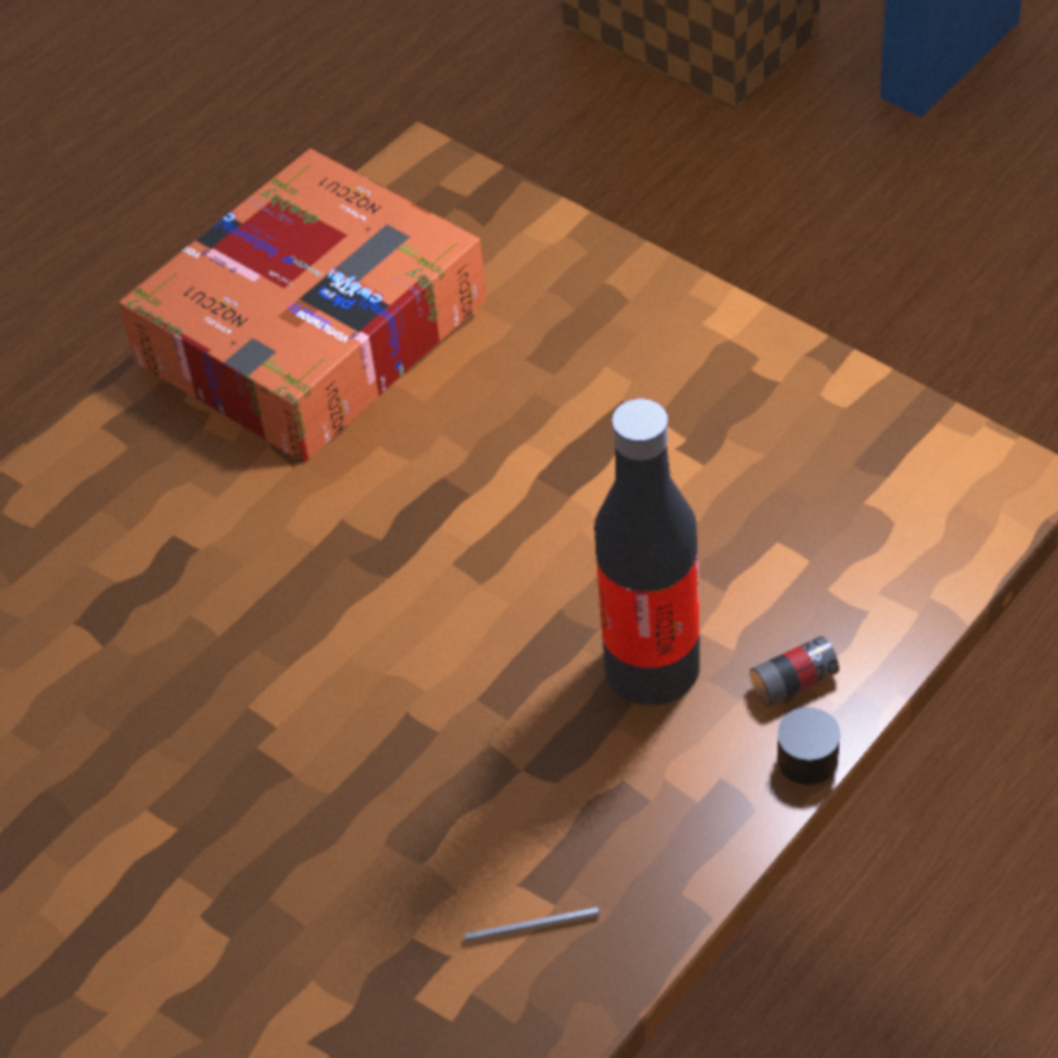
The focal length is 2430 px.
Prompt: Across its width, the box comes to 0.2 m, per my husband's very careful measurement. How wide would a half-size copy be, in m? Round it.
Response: 0.1

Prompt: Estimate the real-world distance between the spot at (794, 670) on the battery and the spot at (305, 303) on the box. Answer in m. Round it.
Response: 0.4

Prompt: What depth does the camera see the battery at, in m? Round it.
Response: 1.5

